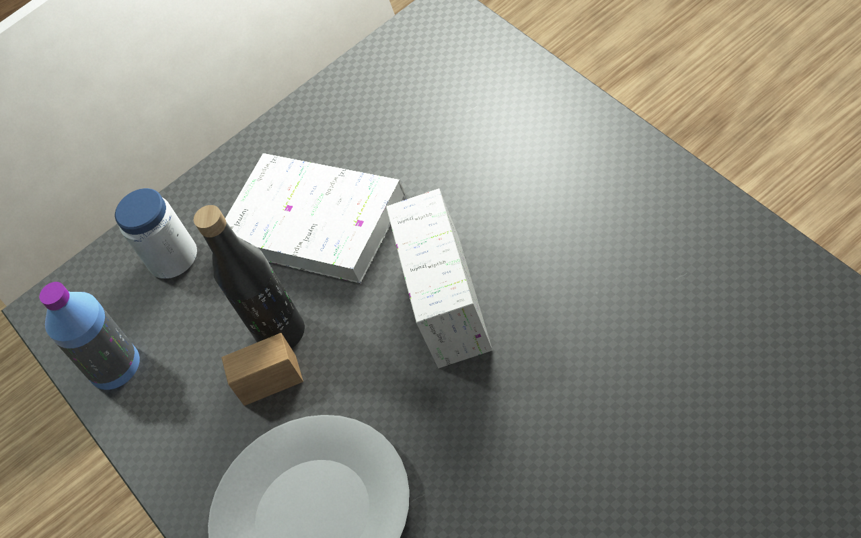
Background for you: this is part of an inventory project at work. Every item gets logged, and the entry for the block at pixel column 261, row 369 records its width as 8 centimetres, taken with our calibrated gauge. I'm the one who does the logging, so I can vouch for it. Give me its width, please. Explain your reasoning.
True span = 8.0 cm (your figure)
No estimate is needed, so the answer is 8.0 cm.
